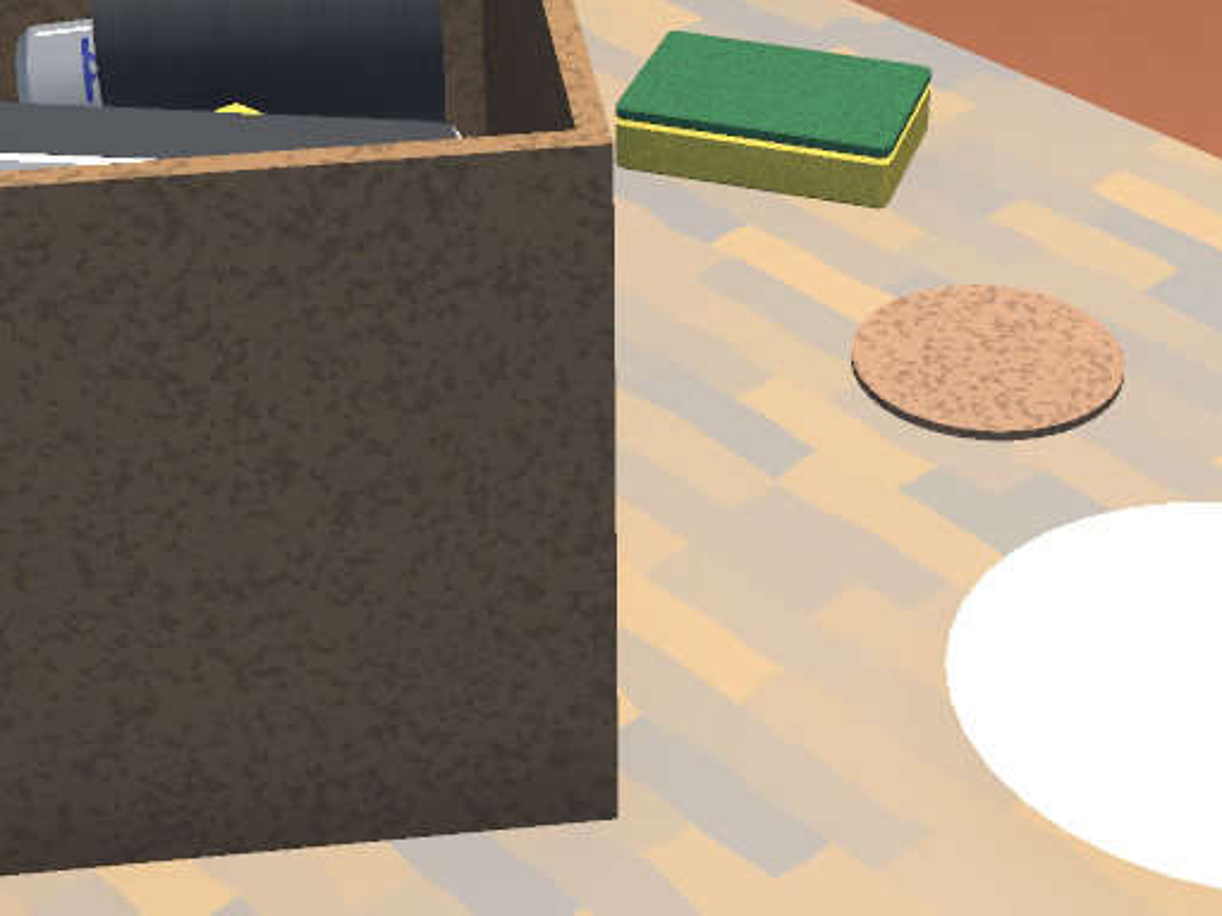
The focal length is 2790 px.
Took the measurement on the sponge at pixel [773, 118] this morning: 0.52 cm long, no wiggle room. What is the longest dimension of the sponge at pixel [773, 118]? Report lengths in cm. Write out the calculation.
0.52 cm can't be right, so I'll go by the picture.
Depth ≈ 111.3 cm
Edges: (621, 97), (920, 139)
Apparent span = √((920 − 621)² + (139 − 97)²) = 302 px
True span = depth × apparent span / focal length = 111.3 × 302 / 2790 = 12.0 cm
